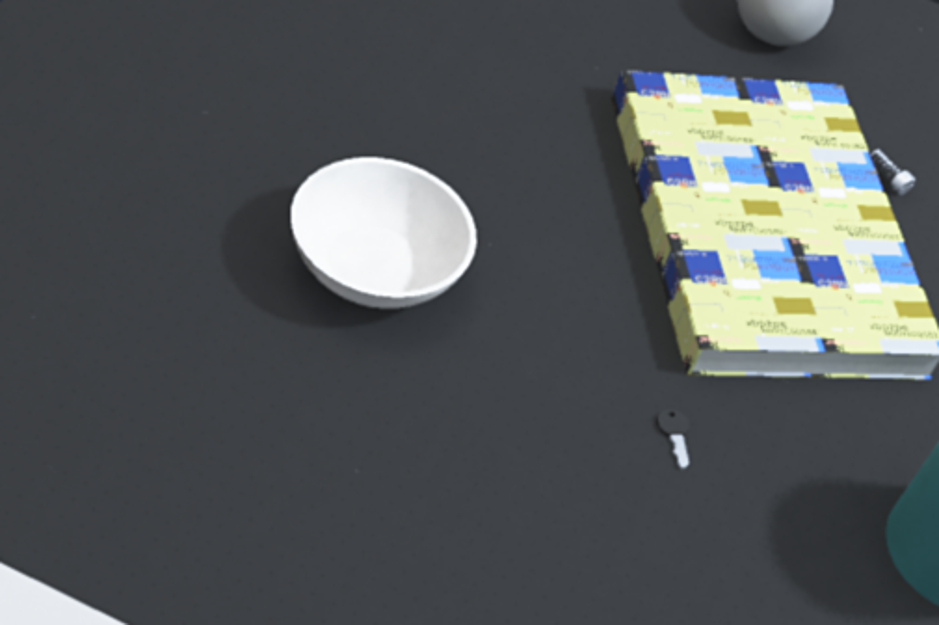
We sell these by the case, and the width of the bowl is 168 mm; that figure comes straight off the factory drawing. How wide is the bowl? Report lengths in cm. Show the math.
Actual size ≈ 16.8 cm (given)
No estimate is needed, so the answer is 16.8 cm.
